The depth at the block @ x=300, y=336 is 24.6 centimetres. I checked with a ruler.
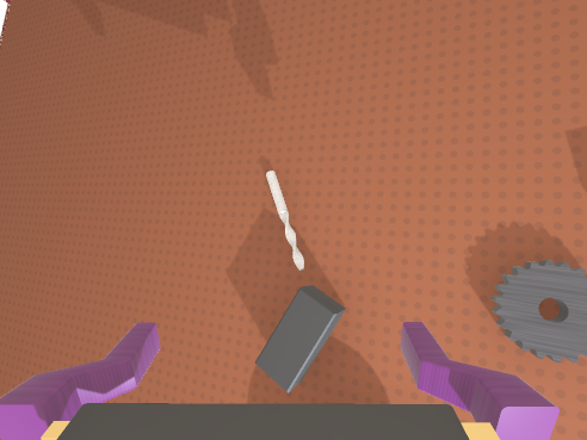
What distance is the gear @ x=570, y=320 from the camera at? That's 20.3 centimetres.
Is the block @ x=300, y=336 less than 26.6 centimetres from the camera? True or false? True
